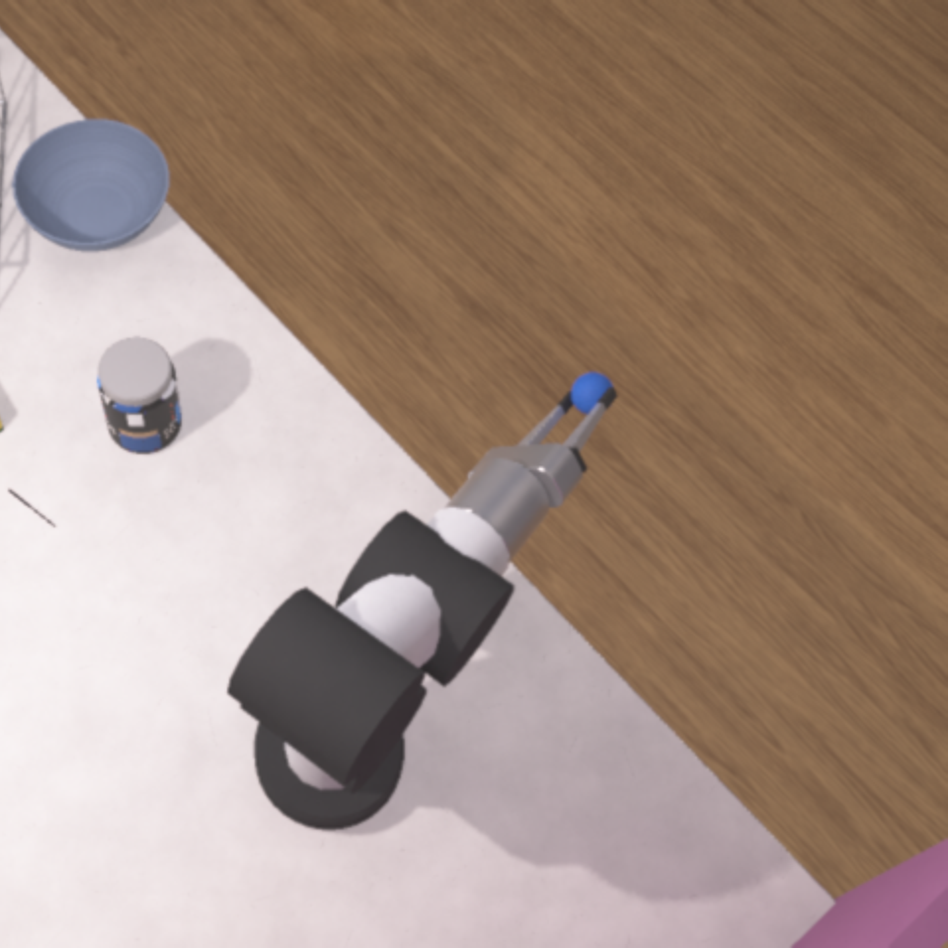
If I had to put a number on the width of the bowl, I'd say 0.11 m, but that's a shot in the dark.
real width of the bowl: 0.16 m
